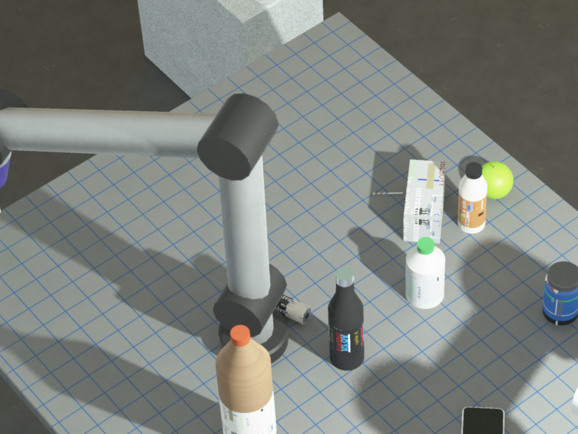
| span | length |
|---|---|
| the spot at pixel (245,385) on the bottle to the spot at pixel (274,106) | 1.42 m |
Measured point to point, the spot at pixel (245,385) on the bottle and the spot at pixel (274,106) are 1.42 m apart.
